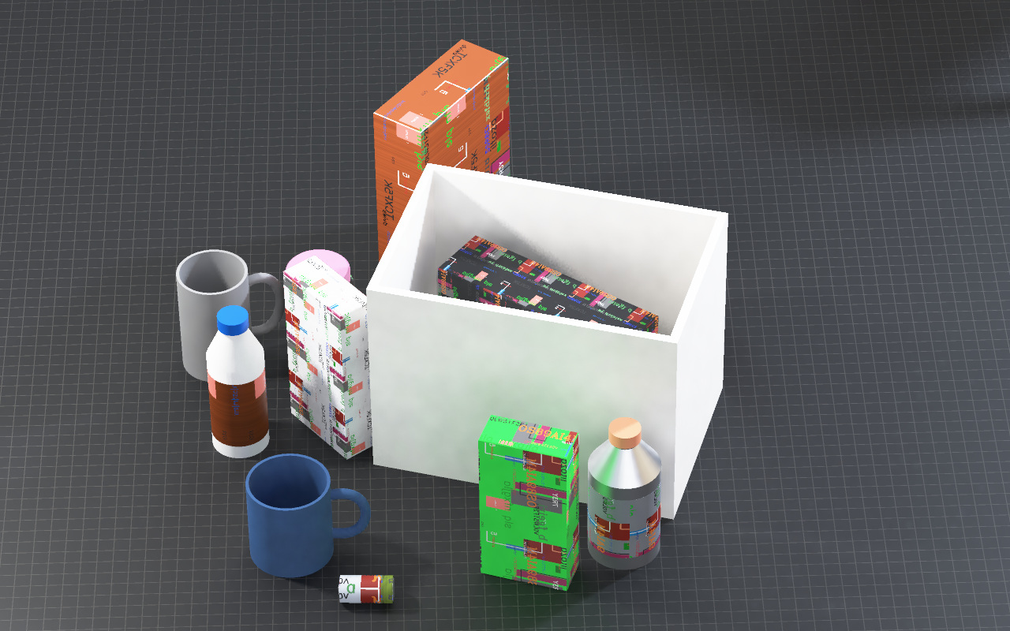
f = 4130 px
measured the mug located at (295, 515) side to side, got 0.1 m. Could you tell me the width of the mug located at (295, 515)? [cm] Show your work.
Actual span ≈ 10.0 cm (given)
There's nothing to calculate: the width is 10.0 cm.
